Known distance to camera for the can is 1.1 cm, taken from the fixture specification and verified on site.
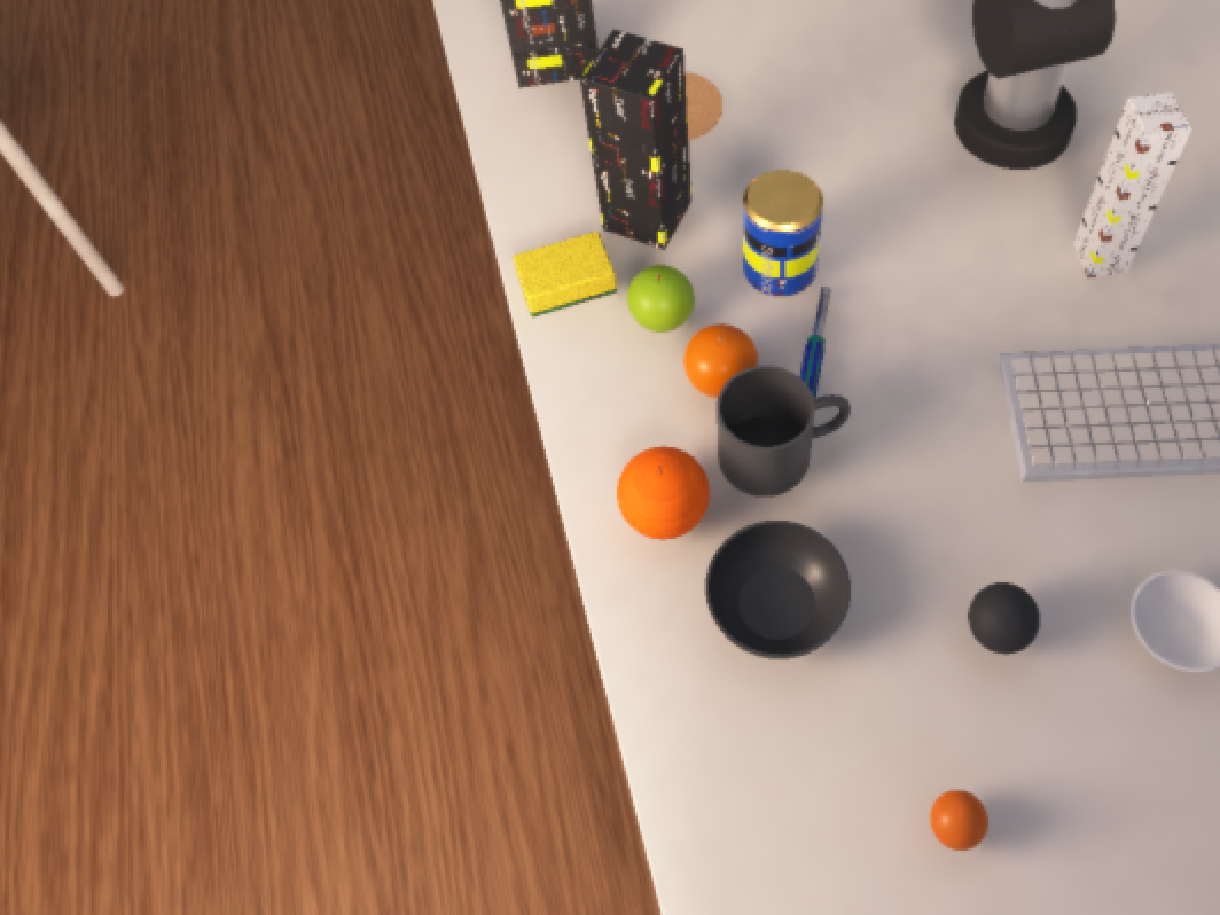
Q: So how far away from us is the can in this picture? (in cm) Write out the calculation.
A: 1.1 cm can't be right, so I'll go by the picture.
Real size ≈ 7.0 cm
Endpoints: (744, 232), (819, 232)
Apparent size = 819 - 744 = 75 px
Focal length ≈ 1190 px
Depth = focal length · real size / apparent size = 1190 · 7.0 / 75 = 111.1 cm
